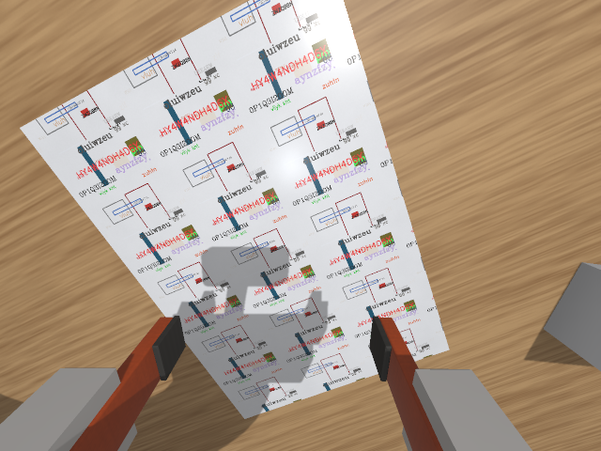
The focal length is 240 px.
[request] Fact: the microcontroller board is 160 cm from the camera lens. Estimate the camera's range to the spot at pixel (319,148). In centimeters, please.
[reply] The z-distance from the camera to the spot at pixel (319,148) is 15.7 cm.
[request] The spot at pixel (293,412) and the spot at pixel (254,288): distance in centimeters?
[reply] Between the spot at pixel (293,412) and the spot at pixel (254,288), the distance is 14.8 cm.
